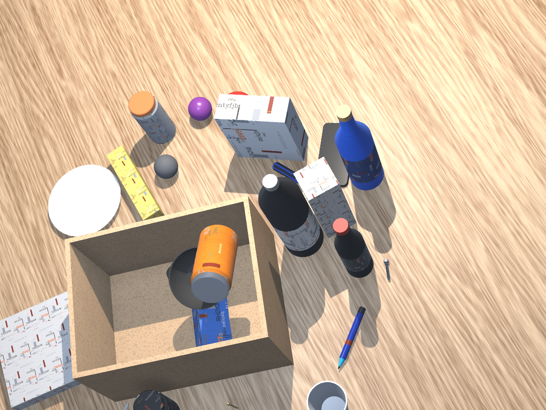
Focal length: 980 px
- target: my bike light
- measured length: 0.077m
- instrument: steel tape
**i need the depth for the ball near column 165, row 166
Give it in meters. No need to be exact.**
It's about 2.3m away.

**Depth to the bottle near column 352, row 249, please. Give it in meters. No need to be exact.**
Approximately 2m.

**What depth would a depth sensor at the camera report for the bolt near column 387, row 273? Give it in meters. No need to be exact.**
I'd say 2.1m.

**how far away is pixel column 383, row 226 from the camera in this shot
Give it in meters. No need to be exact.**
2.1m, roughly.

